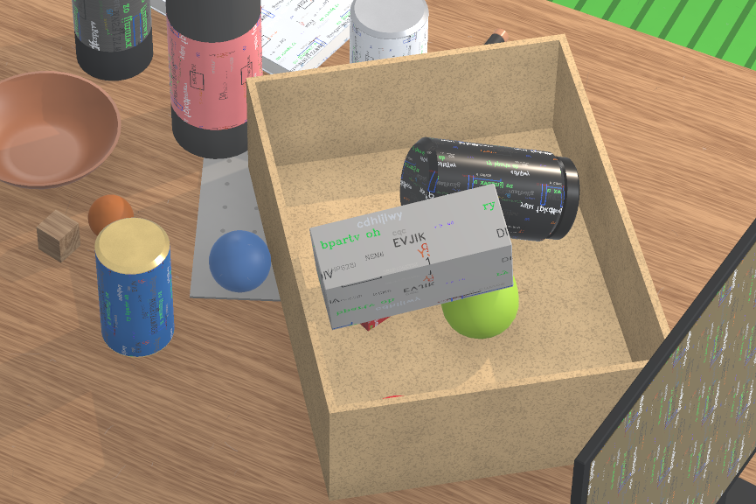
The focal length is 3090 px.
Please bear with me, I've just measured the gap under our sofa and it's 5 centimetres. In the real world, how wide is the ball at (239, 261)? about 6 centimetres
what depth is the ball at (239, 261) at about 279 centimetres
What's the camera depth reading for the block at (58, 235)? about 284 centimetres
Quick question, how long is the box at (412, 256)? about 17 centimetres
